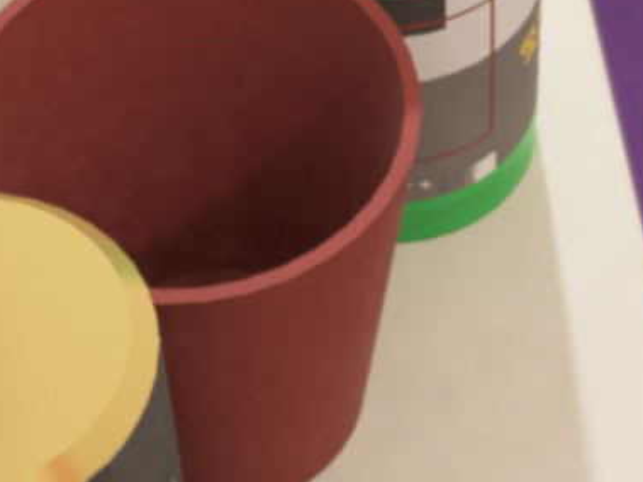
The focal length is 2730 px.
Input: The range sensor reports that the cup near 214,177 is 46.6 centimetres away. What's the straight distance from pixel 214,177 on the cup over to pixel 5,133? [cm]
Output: 4.8 centimetres
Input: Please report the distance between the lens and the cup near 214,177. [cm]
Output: 46.6 centimetres
